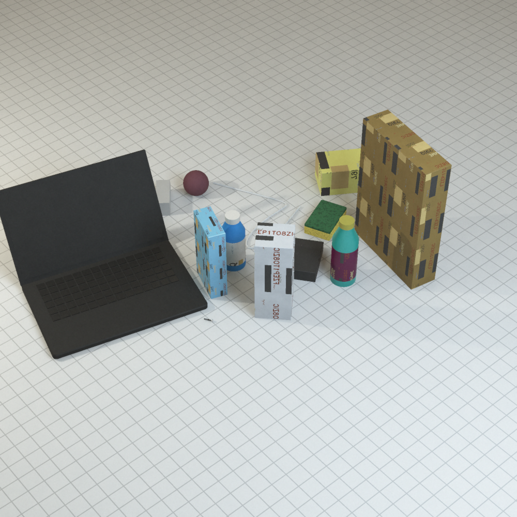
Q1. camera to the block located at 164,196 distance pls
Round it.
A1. around 8 ft

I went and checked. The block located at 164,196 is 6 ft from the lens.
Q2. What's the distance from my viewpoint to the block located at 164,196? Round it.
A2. 6 ft

